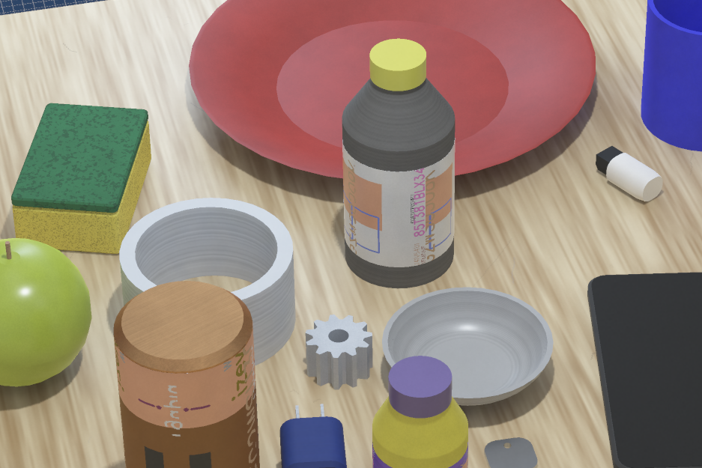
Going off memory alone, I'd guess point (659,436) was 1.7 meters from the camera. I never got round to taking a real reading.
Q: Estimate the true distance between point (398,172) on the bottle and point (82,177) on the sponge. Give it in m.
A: 0.19 meters
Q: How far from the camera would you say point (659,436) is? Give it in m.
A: 1.39 meters
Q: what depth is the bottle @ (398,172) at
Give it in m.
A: 1.45 meters
